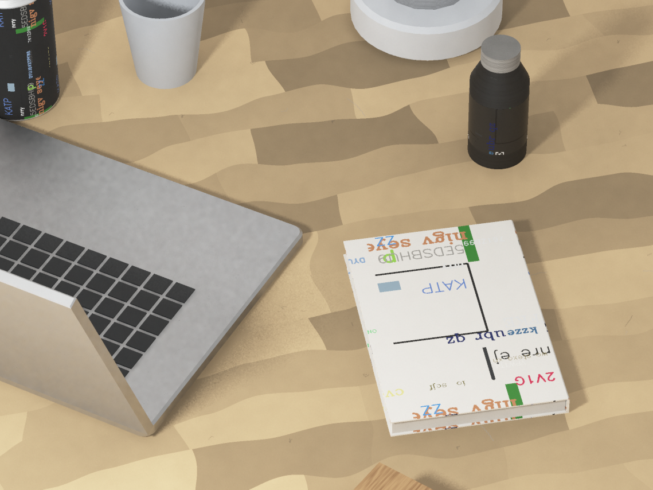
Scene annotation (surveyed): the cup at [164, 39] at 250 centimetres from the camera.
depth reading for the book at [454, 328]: 233 centimetres.
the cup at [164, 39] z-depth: 250 centimetres.
